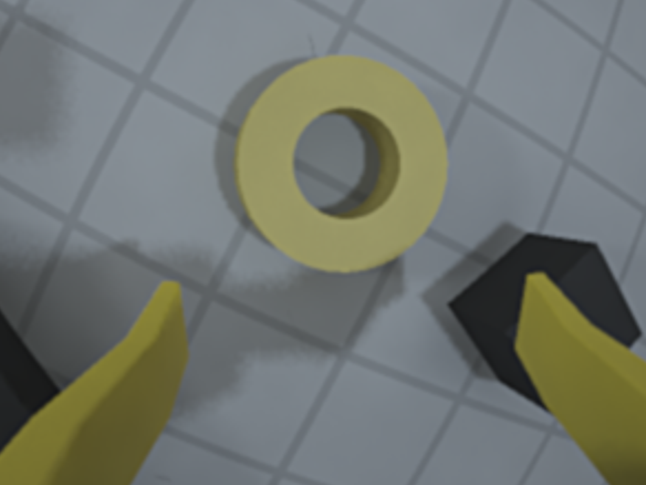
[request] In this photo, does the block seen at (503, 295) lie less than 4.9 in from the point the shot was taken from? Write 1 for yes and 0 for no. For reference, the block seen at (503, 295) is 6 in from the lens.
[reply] 0
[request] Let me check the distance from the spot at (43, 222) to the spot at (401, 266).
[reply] About 4 in
